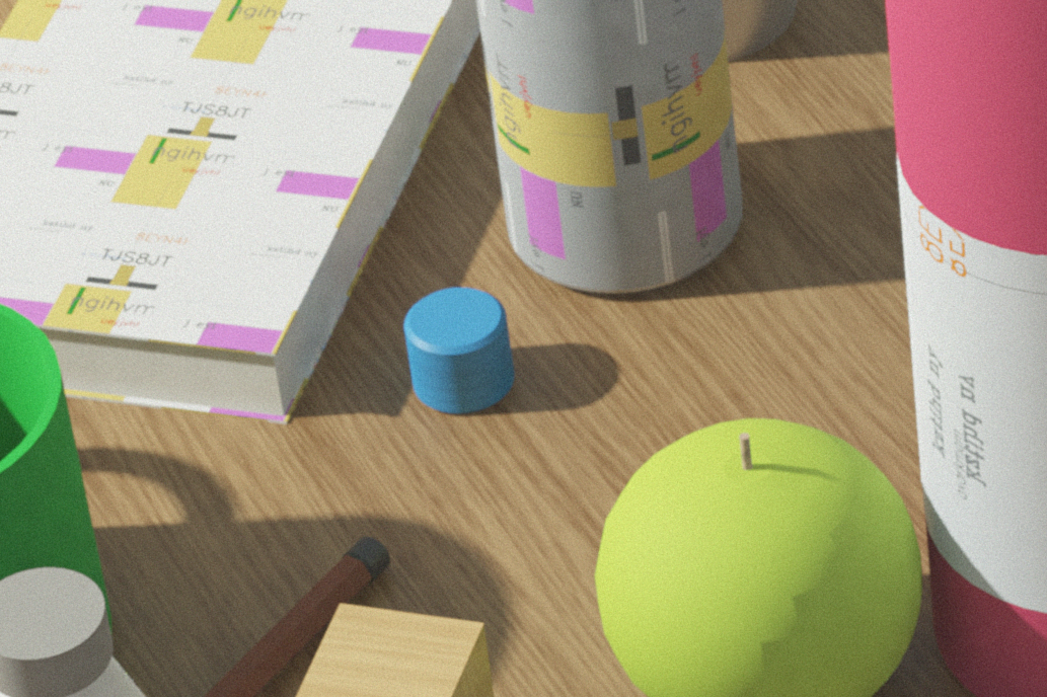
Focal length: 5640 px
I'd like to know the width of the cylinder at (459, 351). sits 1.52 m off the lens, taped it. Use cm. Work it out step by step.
Depth ≈ 152.0 cm, as given
Opposite edges: (409, 357), (510, 343)
Apparent span = √((510 - 409)² + (357 - 343)²) = 102 px
Real span = depth · apparent span / focal length = 152.0 · 102 / 5640 = 2.7 cm
